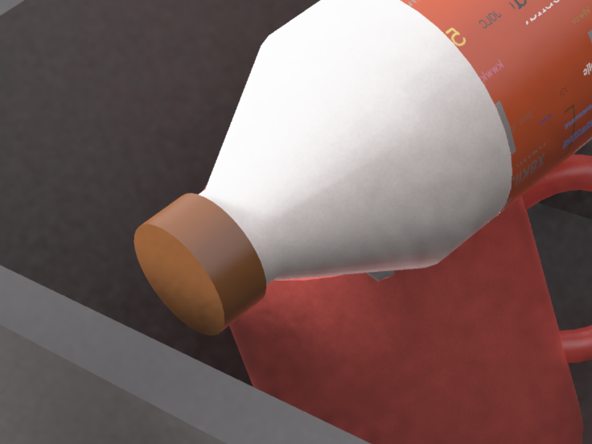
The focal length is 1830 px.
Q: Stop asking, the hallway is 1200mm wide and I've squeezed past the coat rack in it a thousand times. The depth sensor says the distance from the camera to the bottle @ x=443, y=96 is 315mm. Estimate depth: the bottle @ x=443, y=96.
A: 315mm
